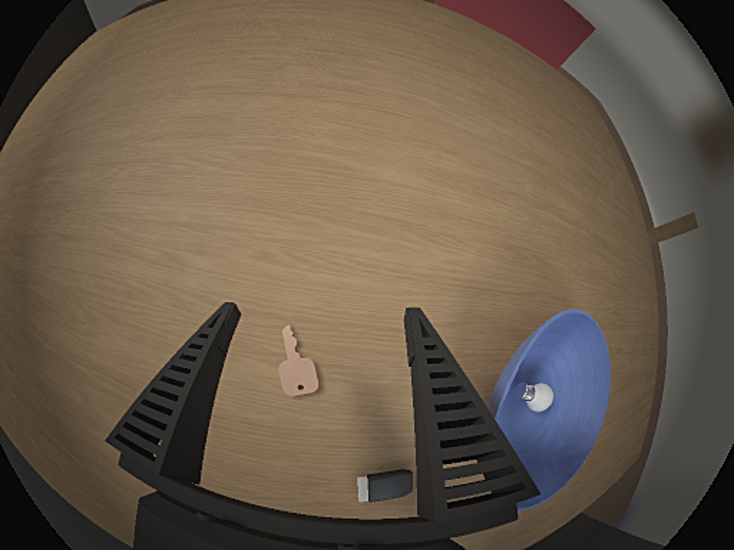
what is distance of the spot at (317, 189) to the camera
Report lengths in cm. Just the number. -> 17.7
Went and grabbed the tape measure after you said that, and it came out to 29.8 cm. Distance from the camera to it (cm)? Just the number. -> 29.8
